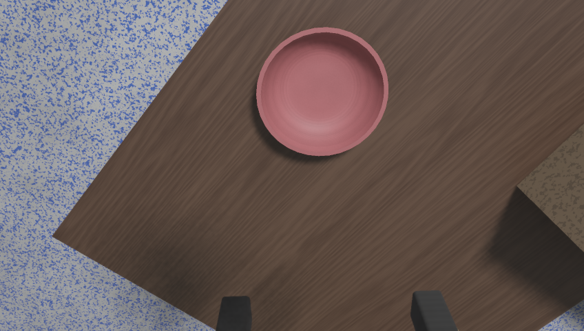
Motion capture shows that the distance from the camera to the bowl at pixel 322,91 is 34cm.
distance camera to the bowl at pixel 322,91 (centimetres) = 34
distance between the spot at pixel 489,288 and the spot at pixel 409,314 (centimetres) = 8.5
